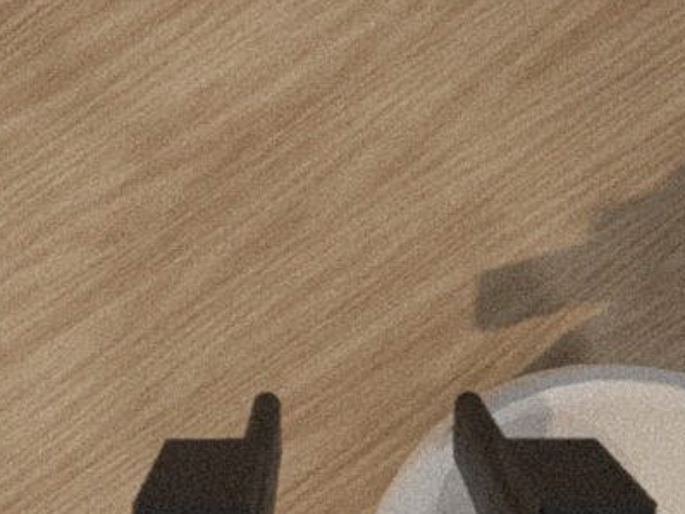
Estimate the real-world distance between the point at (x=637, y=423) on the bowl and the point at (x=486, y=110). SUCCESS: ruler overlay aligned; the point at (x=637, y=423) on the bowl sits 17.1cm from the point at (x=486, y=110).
17.1cm
